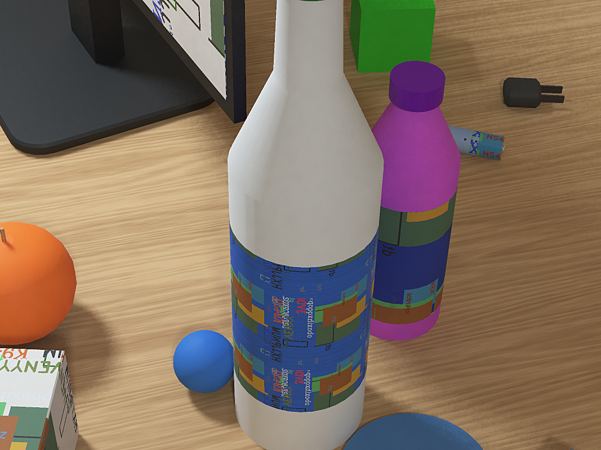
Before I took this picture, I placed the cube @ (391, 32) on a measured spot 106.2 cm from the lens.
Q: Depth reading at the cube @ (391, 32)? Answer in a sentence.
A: The cube @ (391, 32) is at a depth of 106.2 cm.
